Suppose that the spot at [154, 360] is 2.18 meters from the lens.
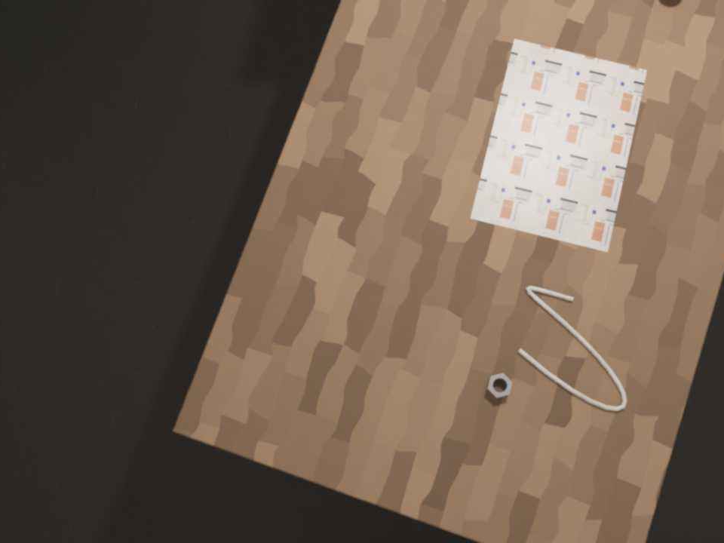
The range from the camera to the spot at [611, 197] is 1.53 meters.
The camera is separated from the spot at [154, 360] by 2.18 meters.
